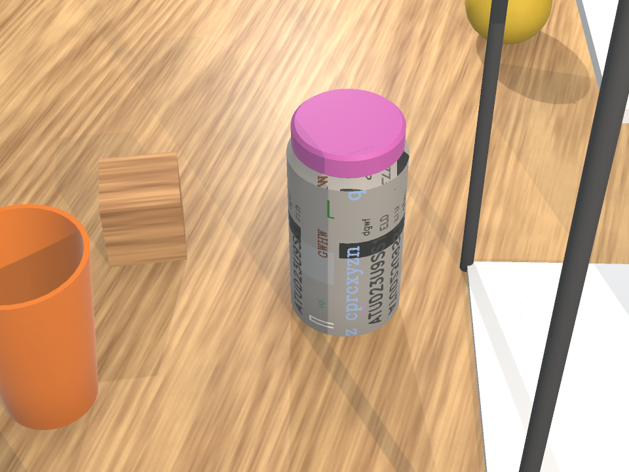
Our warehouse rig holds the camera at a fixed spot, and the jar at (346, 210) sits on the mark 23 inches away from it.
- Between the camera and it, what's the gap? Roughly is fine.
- 23 inches
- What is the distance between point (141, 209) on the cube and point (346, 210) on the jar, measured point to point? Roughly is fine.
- 6 inches
